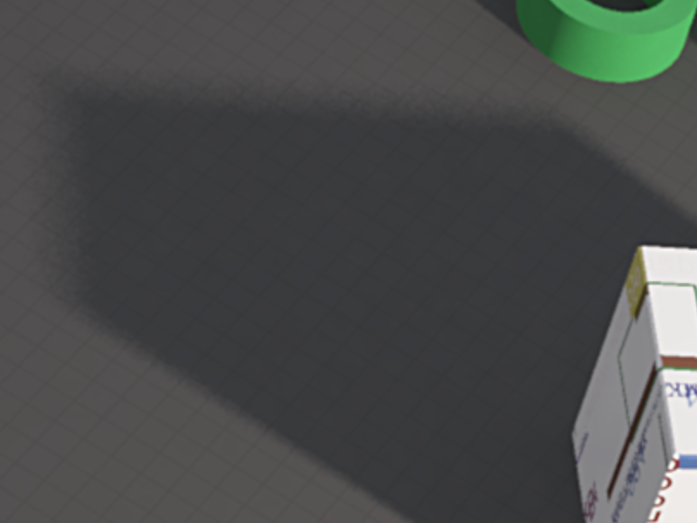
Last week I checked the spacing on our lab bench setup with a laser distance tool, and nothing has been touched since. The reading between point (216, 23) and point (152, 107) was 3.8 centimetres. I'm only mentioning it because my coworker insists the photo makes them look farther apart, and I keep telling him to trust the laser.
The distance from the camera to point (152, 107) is 113.3 centimetres.
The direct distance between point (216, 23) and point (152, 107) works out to 3.8 centimetres.
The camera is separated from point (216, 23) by 115.8 centimetres.
